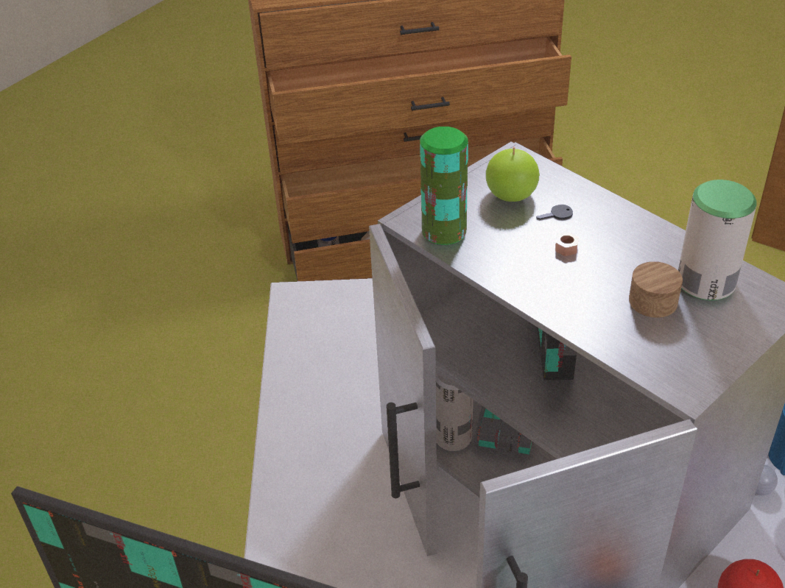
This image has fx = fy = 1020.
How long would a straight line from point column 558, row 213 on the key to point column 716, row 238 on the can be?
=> About 231 millimeters, straight-line.
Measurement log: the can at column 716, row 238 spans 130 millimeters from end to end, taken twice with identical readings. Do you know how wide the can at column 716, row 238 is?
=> 64 millimeters
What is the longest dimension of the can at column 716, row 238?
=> 130 millimeters.
